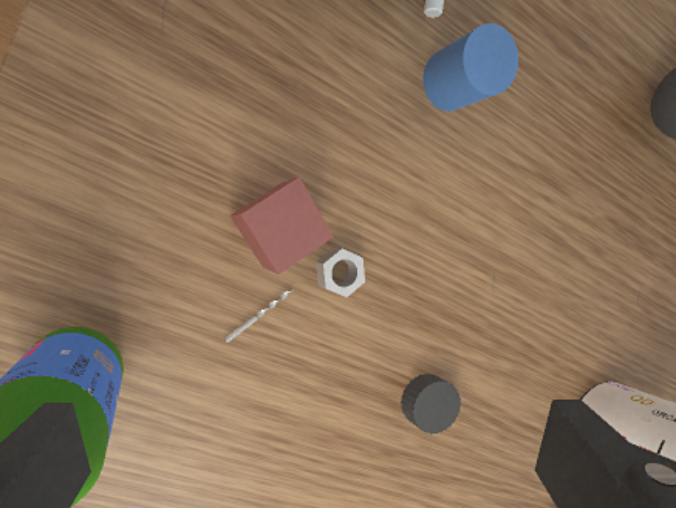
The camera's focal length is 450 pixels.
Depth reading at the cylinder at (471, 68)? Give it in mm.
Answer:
265 mm or so.
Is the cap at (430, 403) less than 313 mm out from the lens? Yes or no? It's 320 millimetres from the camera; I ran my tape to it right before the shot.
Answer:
No.
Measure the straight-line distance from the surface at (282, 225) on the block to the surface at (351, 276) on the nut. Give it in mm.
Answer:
72 mm
